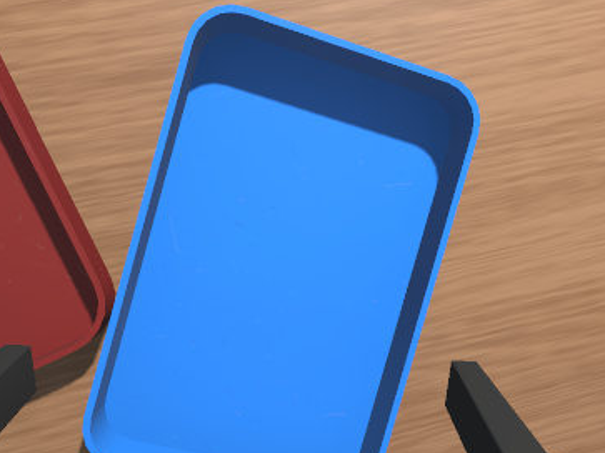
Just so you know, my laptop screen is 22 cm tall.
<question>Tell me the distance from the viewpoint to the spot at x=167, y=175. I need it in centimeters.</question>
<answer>18.7 cm</answer>
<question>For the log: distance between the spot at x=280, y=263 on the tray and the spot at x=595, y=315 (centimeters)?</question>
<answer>13.8 cm</answer>
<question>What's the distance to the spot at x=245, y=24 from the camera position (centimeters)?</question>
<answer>17.9 cm</answer>
